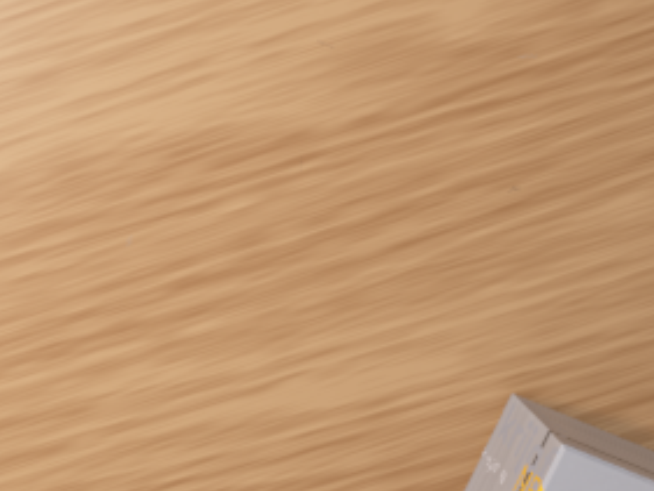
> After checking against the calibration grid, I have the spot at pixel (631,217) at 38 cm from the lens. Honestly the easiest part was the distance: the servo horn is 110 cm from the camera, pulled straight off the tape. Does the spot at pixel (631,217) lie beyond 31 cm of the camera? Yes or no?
Yes.
